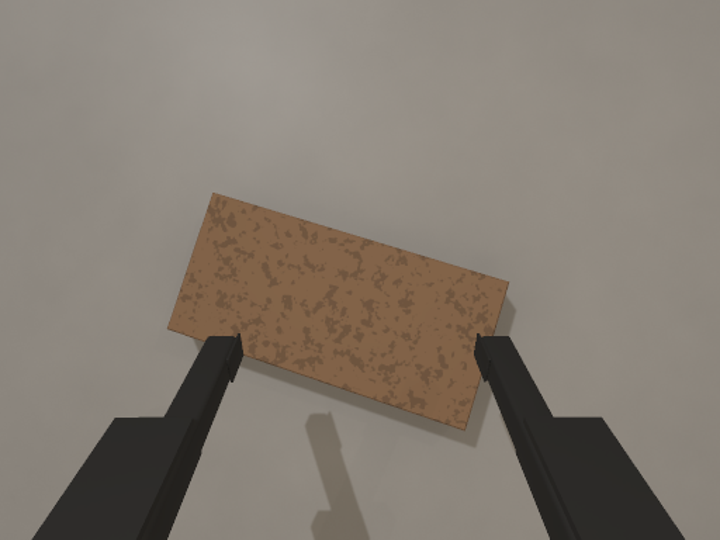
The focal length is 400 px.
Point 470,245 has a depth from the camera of 8 in.
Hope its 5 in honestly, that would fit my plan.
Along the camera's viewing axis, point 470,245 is 8 in out.
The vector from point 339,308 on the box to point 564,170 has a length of 5 in.
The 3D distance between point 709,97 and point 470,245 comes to 5 in.
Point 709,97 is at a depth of 8 in.
